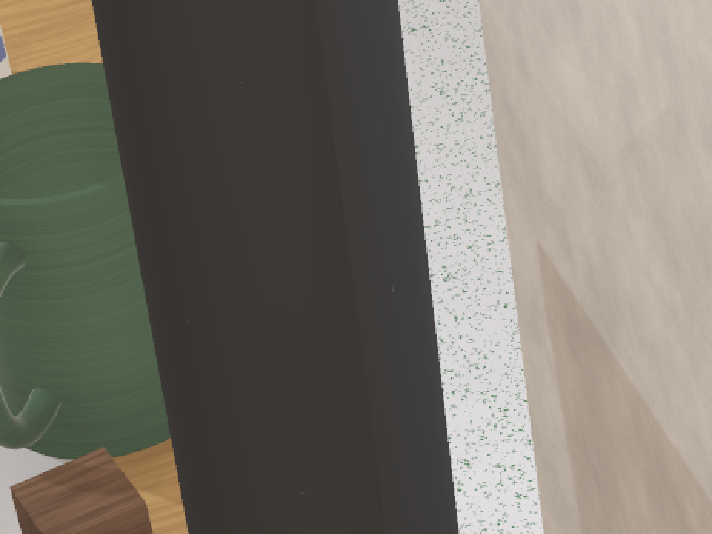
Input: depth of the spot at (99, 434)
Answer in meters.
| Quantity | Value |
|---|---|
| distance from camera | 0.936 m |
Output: Depth: 0.936 m.
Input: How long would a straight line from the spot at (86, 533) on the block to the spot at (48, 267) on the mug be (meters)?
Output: 0.084 m
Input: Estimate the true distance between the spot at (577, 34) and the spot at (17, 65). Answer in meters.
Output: 0.272 m
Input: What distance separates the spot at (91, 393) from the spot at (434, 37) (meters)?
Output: Straight line: 1.36 m.
